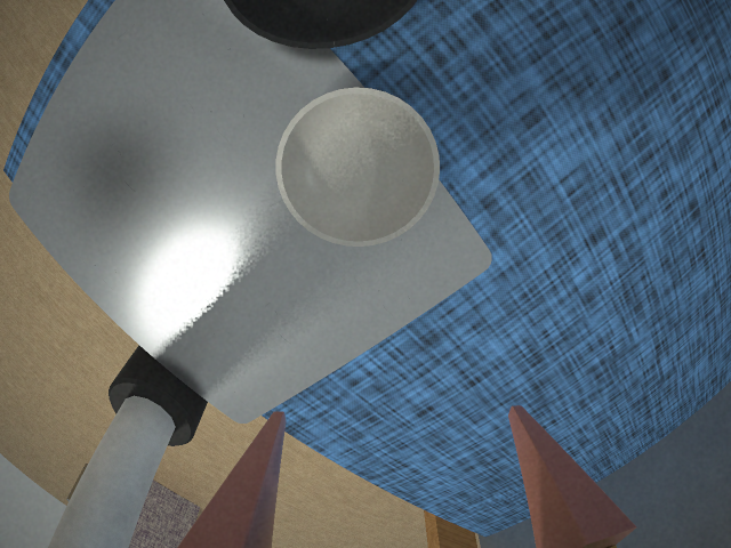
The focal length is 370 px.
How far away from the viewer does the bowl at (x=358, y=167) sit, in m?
0.197 metres
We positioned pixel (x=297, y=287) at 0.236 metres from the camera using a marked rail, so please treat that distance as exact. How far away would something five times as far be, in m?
1.18 metres
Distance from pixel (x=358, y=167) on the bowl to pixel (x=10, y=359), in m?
2.516 metres
